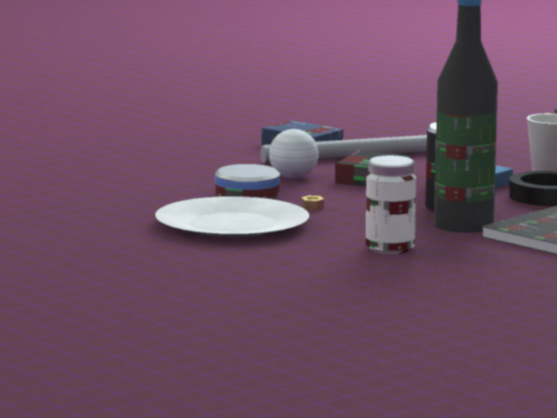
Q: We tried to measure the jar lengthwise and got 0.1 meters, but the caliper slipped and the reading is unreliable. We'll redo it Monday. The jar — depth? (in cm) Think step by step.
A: Physical span ≈ 11.9 cm
Edge pixels: (389, 254), (391, 156)
Apparent span = √((391 − 389)² + (254 − 156)²) = 98 px
Focal length ≈ 2740 px
Distance from the camera = focal length × physical span ÷ apparent span = 2740 × 11.9 ÷ 98 = 332.7 cm
